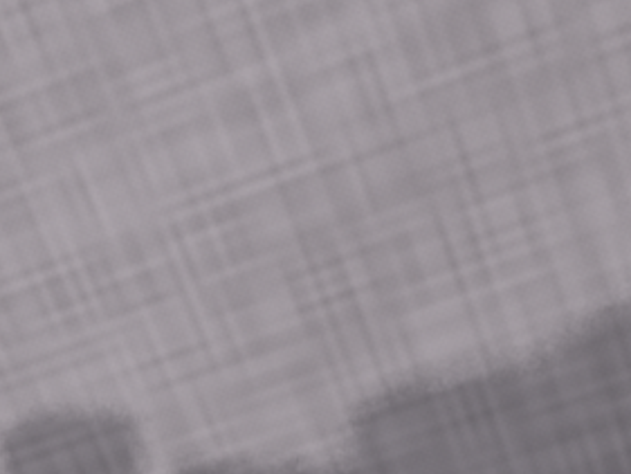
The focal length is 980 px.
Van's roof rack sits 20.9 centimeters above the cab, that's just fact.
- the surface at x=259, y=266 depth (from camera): 15 centimeters
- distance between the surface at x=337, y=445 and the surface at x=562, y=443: 3.5 centimeters
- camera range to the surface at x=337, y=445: 15.5 centimeters
